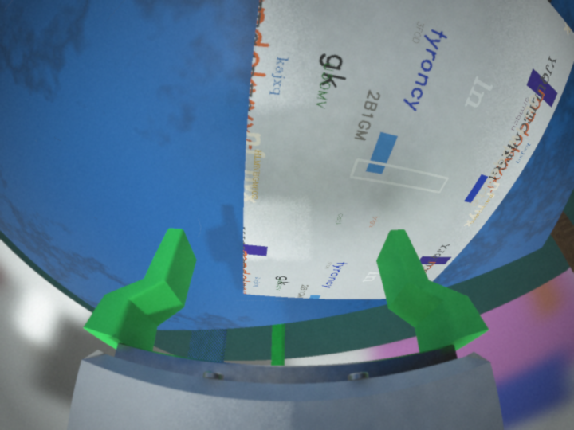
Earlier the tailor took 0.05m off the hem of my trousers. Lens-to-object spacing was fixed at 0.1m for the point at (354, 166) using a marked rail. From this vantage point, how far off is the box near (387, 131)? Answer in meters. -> roughly 0.09m
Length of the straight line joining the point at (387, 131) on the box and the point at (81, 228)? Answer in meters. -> roughly 0.27m
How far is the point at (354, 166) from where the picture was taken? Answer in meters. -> 0.1m
